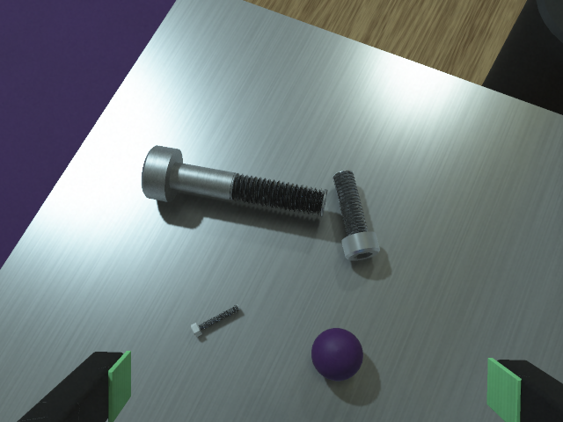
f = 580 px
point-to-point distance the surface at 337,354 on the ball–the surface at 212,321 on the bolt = 7 centimeters.
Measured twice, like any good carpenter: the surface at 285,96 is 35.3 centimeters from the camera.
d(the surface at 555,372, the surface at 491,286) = 5.1 centimeters.
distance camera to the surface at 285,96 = 35.3 centimeters.
